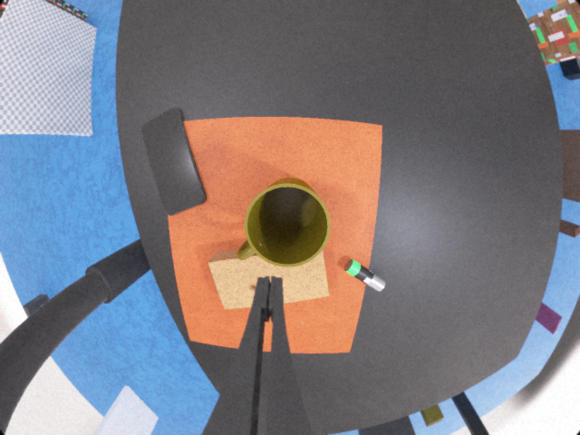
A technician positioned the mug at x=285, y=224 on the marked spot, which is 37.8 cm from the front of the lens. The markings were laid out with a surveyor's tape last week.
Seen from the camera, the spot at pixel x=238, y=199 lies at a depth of 37.5 cm.
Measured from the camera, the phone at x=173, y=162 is 35.2 cm away.
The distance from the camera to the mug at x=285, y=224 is 37.8 cm.
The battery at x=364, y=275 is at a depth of 37.5 cm.
